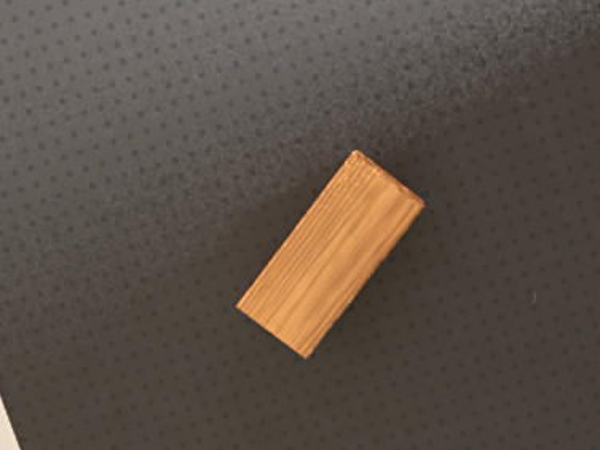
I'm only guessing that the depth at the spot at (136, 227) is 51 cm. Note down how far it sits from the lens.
40.6 cm

